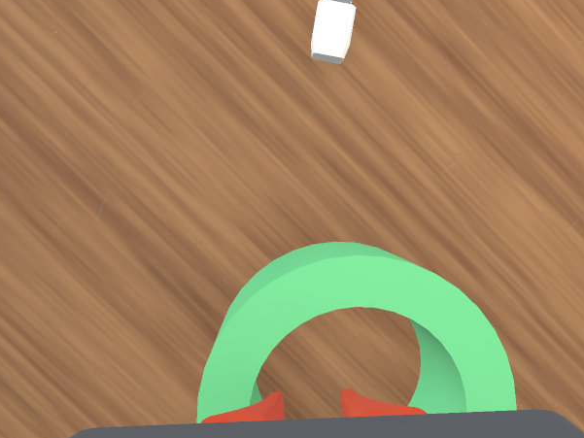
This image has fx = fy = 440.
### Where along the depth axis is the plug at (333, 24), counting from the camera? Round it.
roughly 18 cm

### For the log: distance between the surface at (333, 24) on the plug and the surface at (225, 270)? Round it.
roughly 11 cm

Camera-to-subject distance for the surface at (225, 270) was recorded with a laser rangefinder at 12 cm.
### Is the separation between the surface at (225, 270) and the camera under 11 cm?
no

